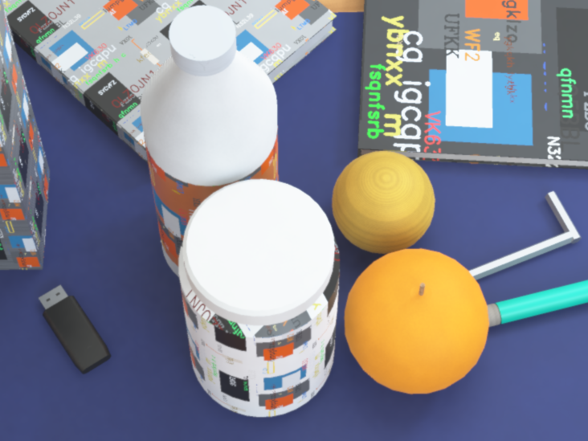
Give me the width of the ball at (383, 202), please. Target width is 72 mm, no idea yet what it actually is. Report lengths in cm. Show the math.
Distance from the camera: about 83.4 cm
Opposite edges: (332, 202), (434, 202)
Span in the image = 434 - 332 = 102 px
Focal length: about 1540 px
Physical span = distance from the camera * span in the image / focal length = 83.4 * 102 / 1540 = 5.5 cm
